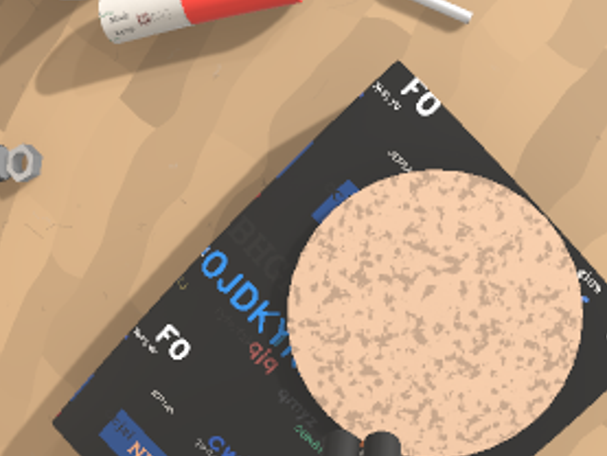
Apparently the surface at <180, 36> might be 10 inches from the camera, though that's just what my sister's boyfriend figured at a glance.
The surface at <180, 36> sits 8 inches from the camera.
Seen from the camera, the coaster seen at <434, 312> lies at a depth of 7 inches.
